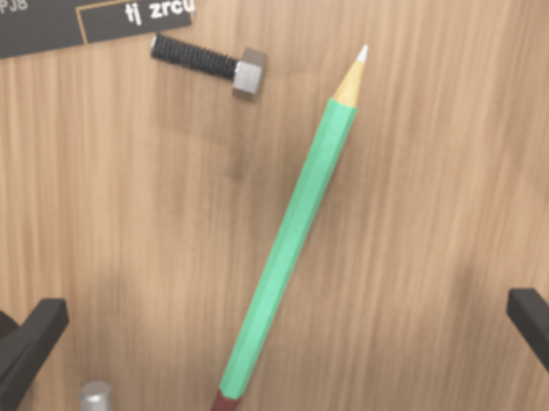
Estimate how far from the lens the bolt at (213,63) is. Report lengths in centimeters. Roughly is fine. 16
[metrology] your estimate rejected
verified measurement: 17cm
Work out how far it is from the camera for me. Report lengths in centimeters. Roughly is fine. 17
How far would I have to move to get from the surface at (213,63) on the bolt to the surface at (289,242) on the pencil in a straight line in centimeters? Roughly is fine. 6
